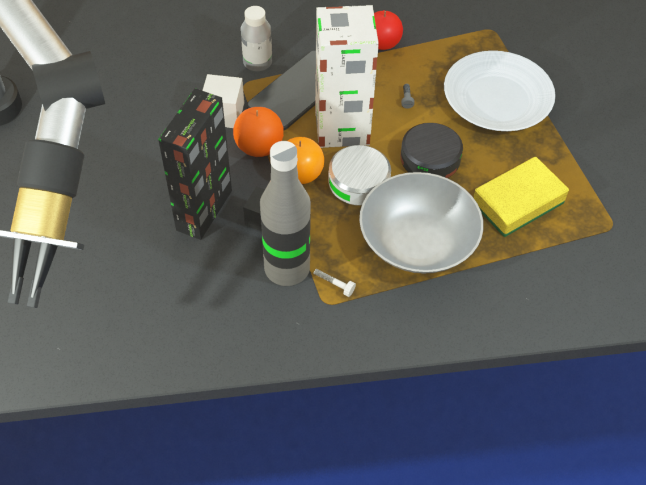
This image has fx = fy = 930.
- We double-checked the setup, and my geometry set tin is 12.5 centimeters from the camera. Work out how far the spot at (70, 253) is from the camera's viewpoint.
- 122.7 centimeters
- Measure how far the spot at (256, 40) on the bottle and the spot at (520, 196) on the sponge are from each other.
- 45 centimeters
